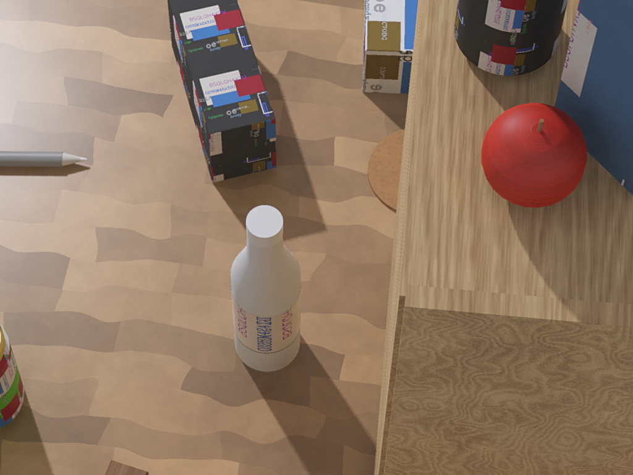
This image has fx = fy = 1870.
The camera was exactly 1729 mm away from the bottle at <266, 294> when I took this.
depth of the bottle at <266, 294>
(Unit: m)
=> That's 1.729 meters.
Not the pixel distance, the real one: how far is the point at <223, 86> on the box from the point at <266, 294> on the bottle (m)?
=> It comes to 0.282 meters.
